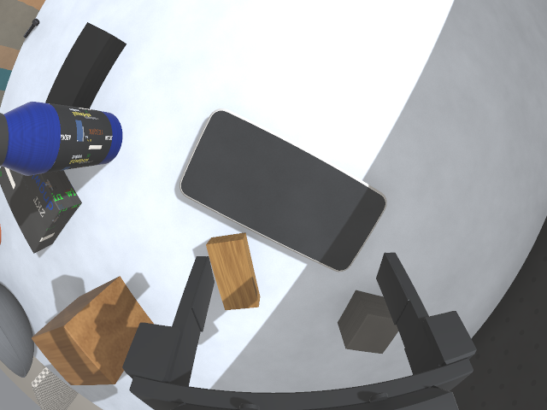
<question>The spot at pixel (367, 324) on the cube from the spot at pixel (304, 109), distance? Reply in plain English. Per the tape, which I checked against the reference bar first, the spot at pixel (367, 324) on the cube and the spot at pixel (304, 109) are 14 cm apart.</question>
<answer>It comes to 14 cm.</answer>
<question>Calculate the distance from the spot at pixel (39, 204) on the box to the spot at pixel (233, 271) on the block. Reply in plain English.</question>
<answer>It comes to 16.1 cm.</answer>
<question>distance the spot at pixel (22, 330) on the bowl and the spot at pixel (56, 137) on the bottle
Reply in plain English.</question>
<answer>It comes to 27.7 cm.</answer>
